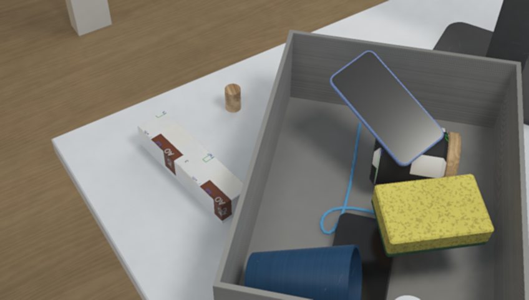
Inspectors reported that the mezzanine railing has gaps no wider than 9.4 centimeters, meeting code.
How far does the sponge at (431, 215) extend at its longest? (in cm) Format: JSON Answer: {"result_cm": 11.7}
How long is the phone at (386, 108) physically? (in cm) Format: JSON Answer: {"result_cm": 14.3}
